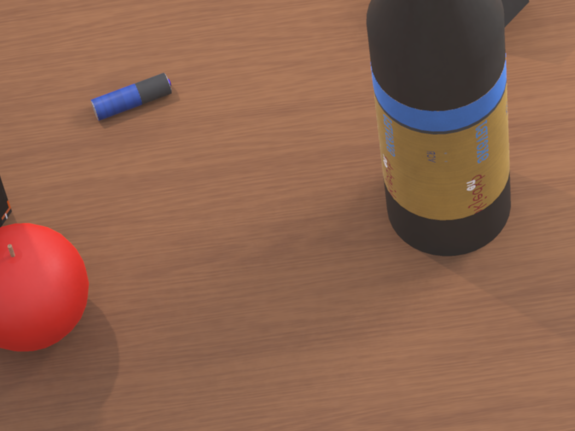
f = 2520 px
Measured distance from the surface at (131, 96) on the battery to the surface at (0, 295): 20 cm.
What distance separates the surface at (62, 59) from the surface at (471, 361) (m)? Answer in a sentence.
I get 0.36 m.
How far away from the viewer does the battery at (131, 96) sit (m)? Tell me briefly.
Depth: 1.65 m.
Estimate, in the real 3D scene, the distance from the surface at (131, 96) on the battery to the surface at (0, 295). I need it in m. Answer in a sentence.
The answer is 0.2 m.
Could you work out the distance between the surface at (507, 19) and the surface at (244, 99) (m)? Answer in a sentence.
It comes to 0.18 m.
